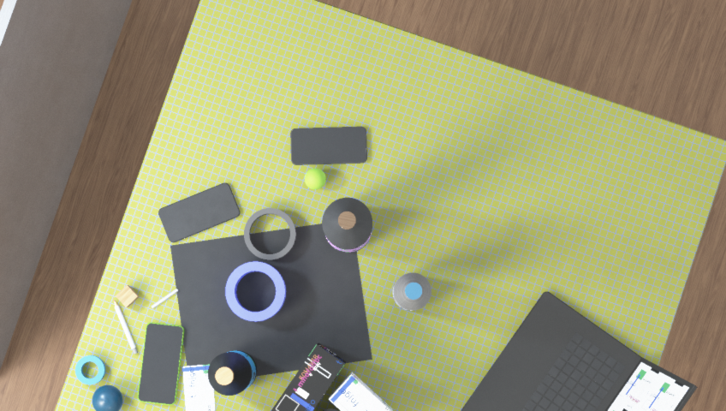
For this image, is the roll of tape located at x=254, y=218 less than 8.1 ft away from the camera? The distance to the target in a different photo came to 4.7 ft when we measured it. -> no
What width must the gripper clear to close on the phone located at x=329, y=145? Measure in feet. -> approximately 0.2 ft
